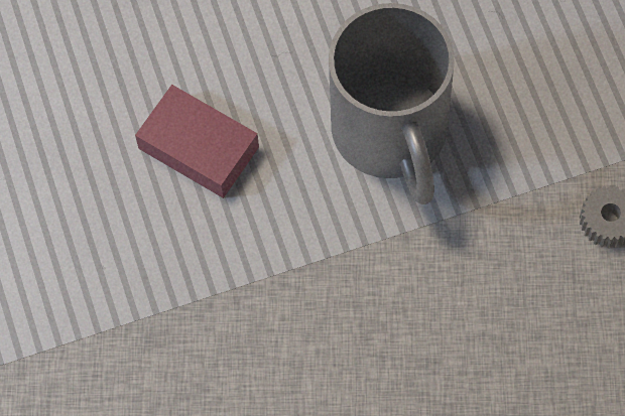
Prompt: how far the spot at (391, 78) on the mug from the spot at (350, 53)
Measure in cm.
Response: It's about 5.4 centimeters.

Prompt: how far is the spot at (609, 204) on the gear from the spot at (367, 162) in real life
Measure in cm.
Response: Estimated: 14.5 centimeters.

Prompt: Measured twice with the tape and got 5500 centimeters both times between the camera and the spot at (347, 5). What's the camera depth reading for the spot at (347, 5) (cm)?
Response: That 5500 centimeters doesn't fit this picture. I'd estimate 122.9 centimeters.

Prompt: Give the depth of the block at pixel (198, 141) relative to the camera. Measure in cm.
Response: About 117.5 centimeters from the camera.

